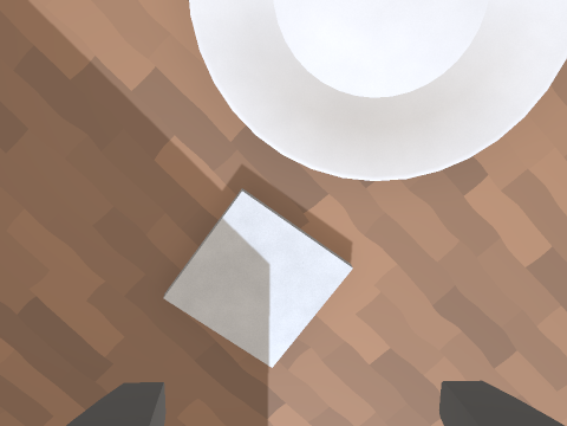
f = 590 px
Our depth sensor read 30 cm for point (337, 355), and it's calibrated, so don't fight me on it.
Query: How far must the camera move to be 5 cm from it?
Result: 25 cm
